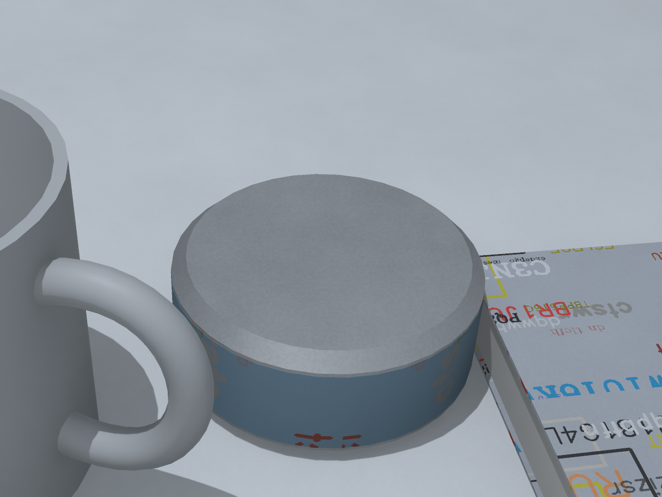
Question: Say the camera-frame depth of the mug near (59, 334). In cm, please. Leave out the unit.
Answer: 22.8

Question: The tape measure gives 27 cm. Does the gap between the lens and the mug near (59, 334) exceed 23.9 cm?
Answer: Yes.

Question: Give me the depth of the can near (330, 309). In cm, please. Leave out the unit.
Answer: 31.1

